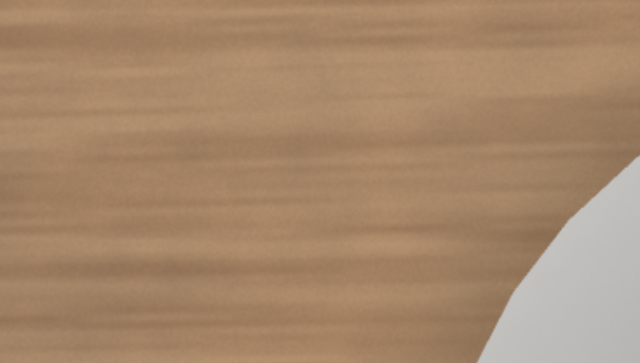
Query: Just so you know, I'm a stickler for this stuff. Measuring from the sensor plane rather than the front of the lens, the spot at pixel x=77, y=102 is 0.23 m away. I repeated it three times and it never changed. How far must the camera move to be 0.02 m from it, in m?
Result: 0.21 m
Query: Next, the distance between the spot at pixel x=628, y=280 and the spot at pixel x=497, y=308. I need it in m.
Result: 0.03 m
